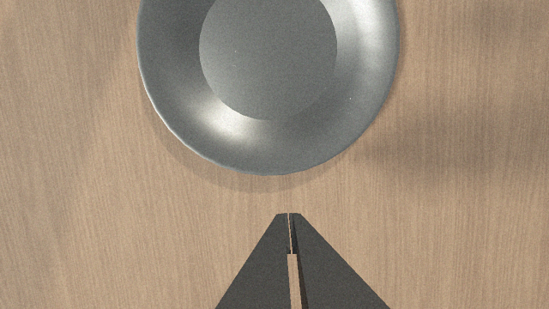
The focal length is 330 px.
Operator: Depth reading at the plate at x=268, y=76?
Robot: 0.237 metres.
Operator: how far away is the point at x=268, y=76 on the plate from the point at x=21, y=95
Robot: 0.184 metres.
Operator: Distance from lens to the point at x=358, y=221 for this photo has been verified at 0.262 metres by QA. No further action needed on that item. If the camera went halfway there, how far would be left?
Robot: 0.131 metres.
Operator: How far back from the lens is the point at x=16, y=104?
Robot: 0.249 metres.
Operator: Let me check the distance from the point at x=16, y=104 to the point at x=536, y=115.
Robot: 0.384 metres.
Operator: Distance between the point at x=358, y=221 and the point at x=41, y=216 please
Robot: 0.254 metres.
